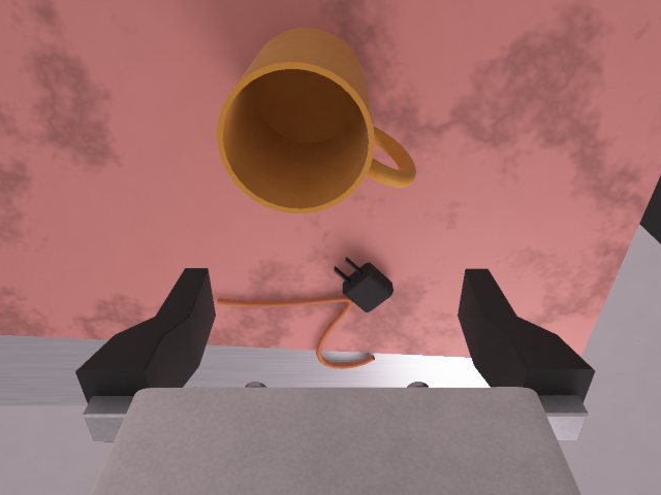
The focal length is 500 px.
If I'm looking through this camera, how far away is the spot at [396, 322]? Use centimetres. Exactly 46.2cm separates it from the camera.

46.2

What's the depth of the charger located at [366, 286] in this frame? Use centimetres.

41.4

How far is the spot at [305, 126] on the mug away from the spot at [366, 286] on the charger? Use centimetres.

14

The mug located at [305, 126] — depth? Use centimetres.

36.1

